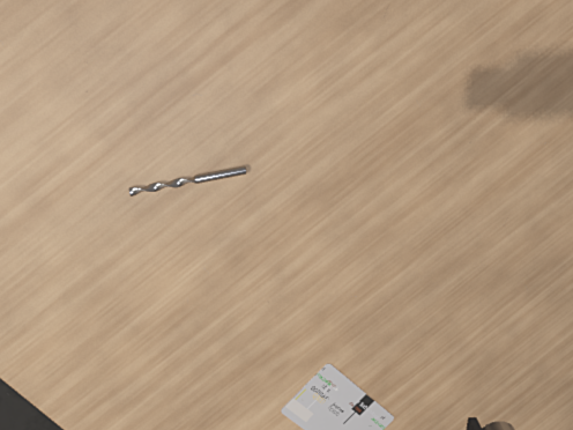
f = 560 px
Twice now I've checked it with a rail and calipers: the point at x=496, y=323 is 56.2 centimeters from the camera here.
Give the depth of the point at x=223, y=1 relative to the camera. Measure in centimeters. 41.1 centimeters
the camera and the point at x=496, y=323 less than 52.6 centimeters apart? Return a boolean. False
